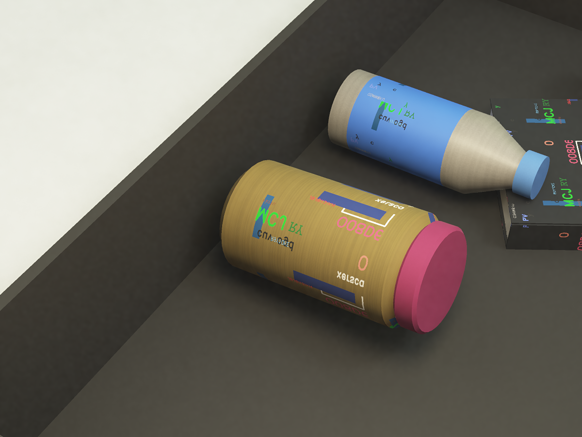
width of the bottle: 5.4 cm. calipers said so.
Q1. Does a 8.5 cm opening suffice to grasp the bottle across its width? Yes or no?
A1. Yes

